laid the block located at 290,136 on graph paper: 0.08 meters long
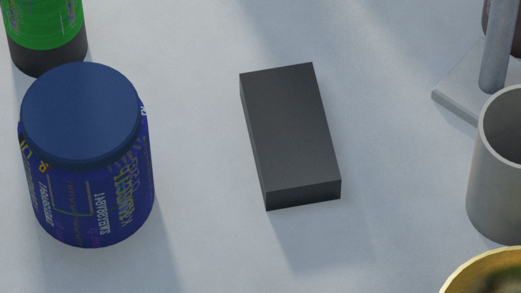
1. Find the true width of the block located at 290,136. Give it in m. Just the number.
0.04
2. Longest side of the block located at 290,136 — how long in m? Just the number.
0.08
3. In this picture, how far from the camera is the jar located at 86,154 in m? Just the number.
0.97
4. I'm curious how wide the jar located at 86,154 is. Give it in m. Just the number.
0.06
